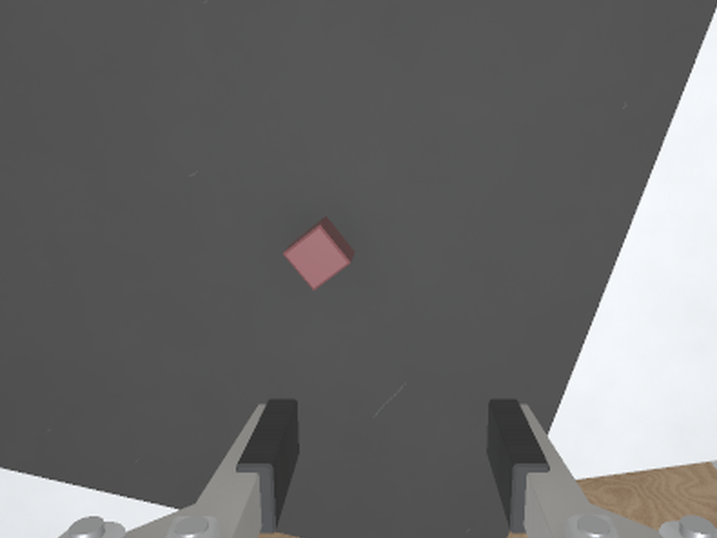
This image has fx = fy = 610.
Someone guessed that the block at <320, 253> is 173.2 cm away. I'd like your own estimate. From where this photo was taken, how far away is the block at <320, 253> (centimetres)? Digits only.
36.5
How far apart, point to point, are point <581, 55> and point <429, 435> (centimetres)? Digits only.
26.6
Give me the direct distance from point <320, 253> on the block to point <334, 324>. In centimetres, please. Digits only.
6.4
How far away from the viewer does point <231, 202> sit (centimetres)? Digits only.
39.1
